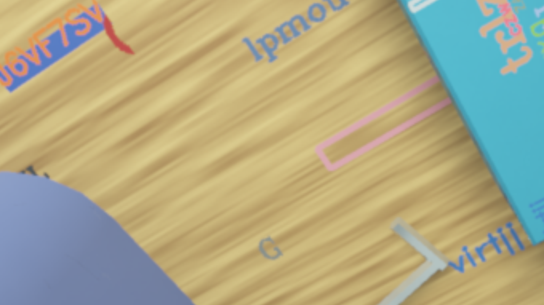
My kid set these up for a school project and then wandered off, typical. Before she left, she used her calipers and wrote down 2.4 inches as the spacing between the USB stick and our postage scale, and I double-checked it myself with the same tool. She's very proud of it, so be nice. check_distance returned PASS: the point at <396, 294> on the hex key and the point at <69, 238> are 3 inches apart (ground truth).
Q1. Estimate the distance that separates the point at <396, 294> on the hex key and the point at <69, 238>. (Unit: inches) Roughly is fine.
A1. 3 inches

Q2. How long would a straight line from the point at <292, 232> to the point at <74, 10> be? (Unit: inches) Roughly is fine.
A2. 3 inches

